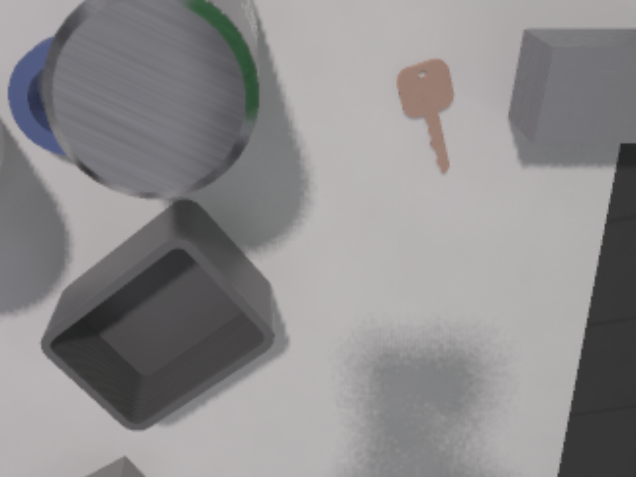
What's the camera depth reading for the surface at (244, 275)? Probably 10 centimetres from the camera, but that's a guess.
36.7 centimetres
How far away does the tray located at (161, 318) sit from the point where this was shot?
39.7 centimetres
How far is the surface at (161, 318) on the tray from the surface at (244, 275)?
6 centimetres
